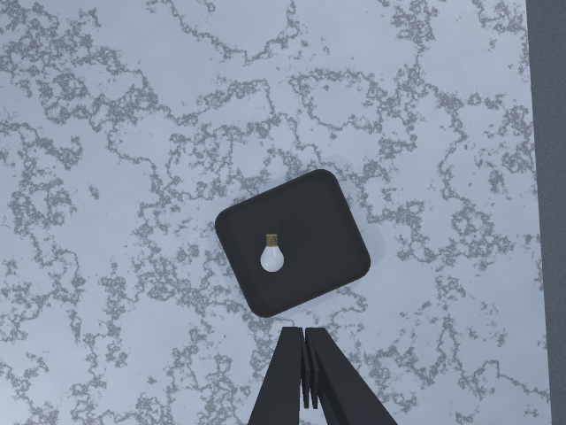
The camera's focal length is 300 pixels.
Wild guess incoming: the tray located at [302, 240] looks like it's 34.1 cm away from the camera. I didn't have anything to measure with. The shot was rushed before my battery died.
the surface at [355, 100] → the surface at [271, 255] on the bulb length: 18.8 cm.
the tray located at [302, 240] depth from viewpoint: 32.4 cm.
